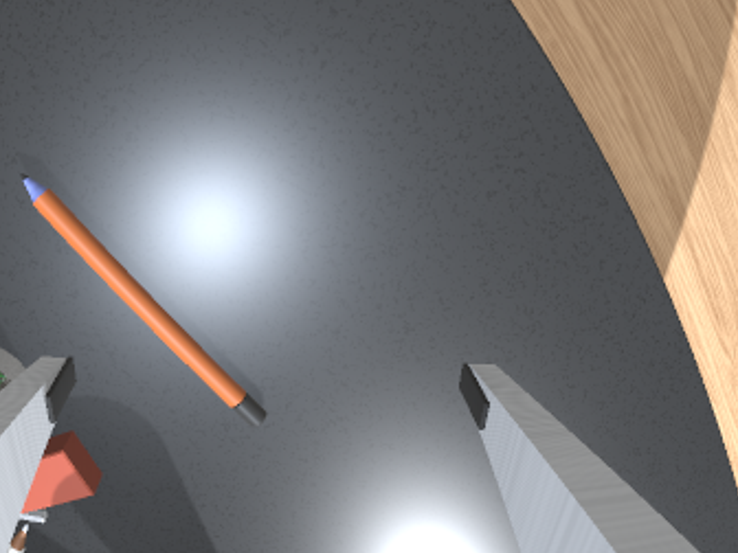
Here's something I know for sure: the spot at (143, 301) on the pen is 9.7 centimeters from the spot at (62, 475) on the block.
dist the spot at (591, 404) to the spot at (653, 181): 100.8 centimeters.
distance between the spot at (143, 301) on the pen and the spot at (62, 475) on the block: 9.7 centimeters.
